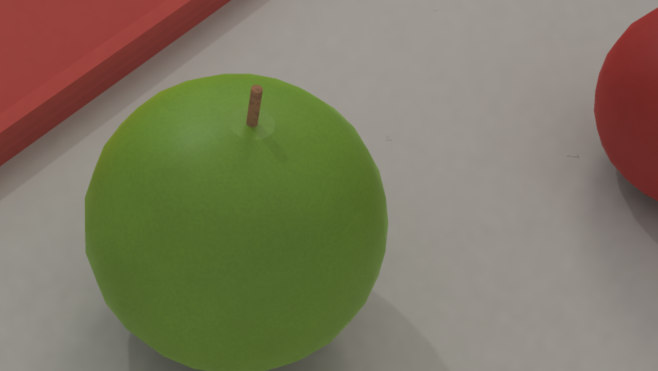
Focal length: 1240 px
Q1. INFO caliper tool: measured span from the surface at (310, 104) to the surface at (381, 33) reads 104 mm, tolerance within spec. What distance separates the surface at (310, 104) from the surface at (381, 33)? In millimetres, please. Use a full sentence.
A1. The surface at (310, 104) and the surface at (381, 33) are 104 mm apart.

